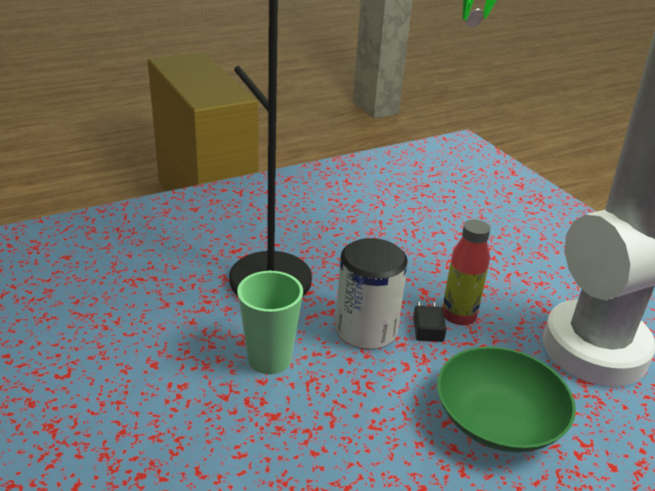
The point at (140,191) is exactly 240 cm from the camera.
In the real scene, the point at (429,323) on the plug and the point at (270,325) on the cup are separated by 20.5 cm, point to point.
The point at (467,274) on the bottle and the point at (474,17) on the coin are 34.2 cm apart.
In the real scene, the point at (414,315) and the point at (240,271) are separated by 22.7 cm, point to point.
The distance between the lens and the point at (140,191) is 240 cm.
